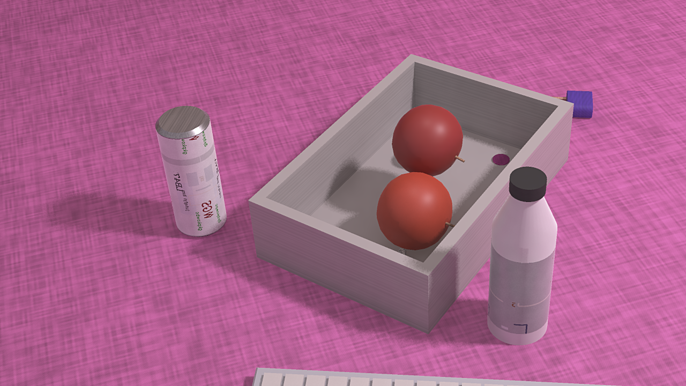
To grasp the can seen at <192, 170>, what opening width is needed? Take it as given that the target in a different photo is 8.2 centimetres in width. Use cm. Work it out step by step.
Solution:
Depth ≈ 100.2 cm
Endpoints: (166, 176), (217, 166)
Span in pixels = √((217 - 166)² + (176 - 166)²) = 52 px
Focal length ≈ 1010 px
True span = depth × span in pixels / focal length = 100.2 × 52 / 1010 = 5.2 cm
